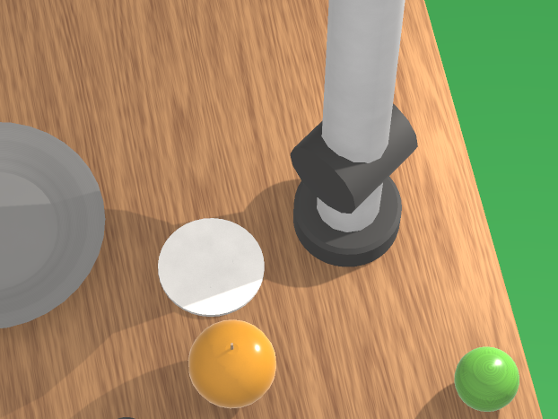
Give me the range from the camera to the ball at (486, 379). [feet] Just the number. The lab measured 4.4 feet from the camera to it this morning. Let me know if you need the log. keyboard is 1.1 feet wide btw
4.4
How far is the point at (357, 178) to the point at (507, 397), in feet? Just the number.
0.6
